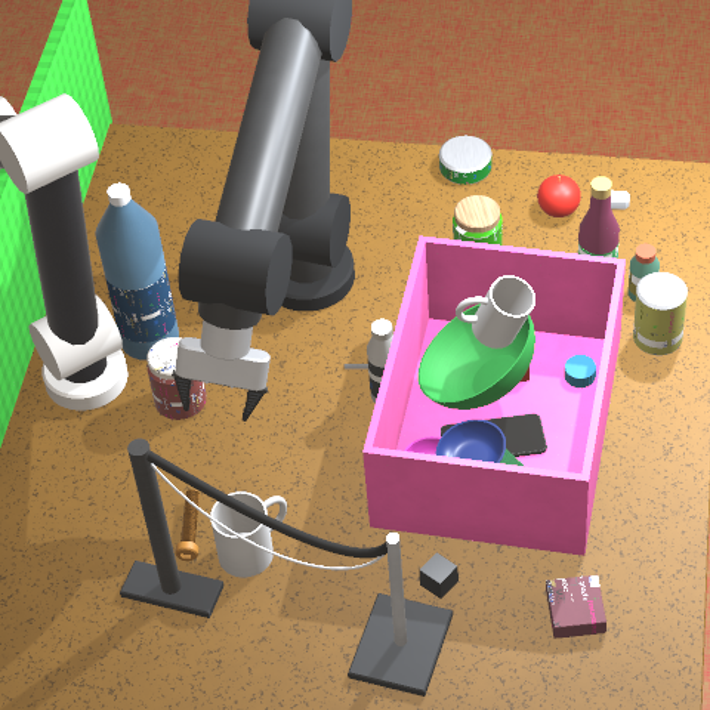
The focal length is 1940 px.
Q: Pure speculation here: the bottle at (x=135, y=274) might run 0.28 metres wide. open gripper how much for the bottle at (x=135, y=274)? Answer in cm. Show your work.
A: Depth ≈ 277.0 cm
Edges: (105, 277), (165, 265)
Size in pixels = √((165 − 105)² + (277 − 265)²) = 61 px
Physical size = depth × size in pixels ÷ focal length = 277.0 × 61 ÷ 1940 = 8.7 cm
